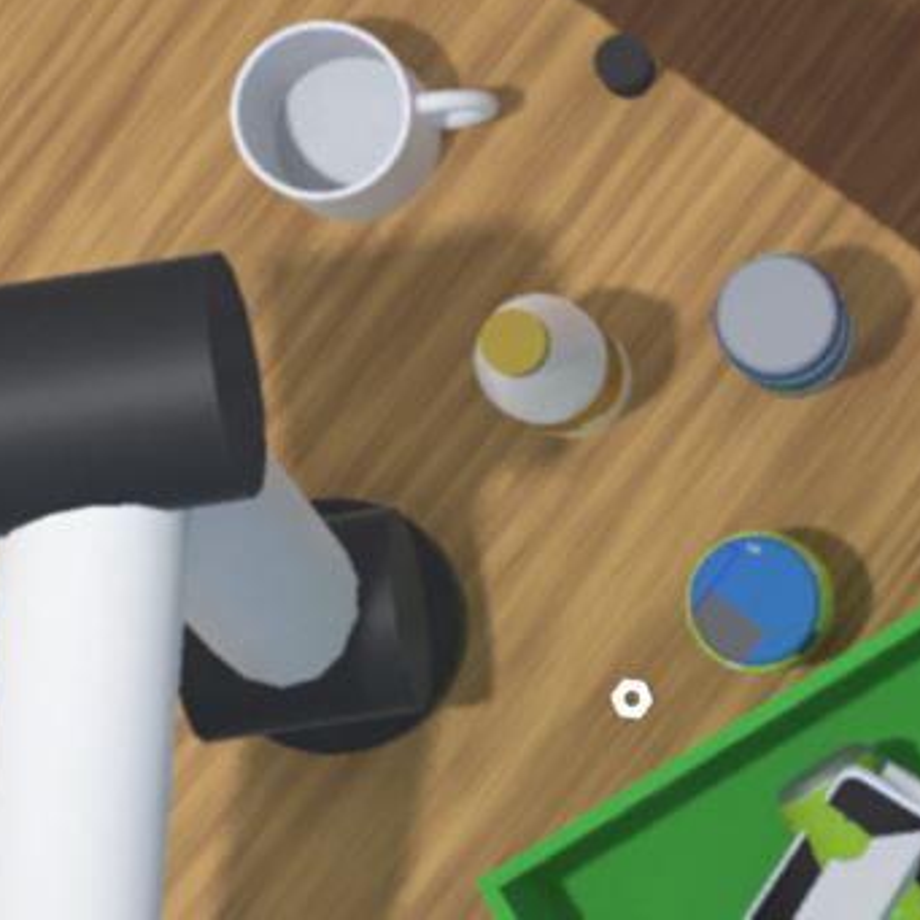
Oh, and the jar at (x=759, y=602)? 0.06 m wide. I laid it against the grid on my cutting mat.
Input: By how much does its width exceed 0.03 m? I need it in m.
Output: 0.03 m
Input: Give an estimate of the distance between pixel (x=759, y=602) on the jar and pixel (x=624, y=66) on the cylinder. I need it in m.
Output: 0.25 m
